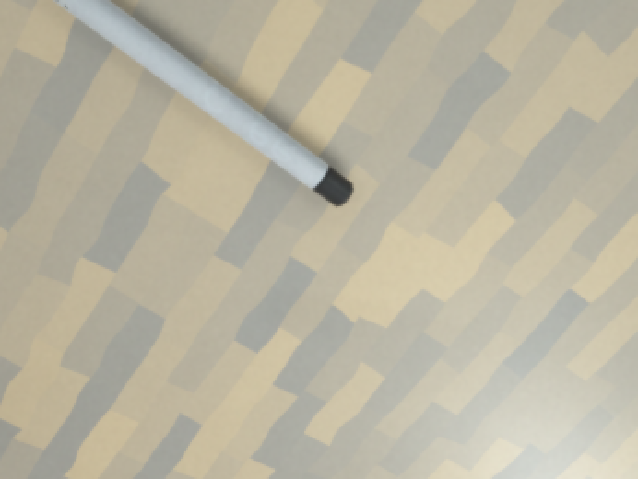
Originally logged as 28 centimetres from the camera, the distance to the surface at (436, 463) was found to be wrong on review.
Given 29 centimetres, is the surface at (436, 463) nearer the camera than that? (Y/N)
Y

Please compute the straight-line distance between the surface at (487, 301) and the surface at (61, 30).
A string stretched from the surface at (487, 301) to the surface at (61, 30) would measure 15 centimetres.

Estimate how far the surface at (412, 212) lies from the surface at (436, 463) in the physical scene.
A straight line from the surface at (436, 463) to the surface at (412, 212) would be 10 centimetres long.

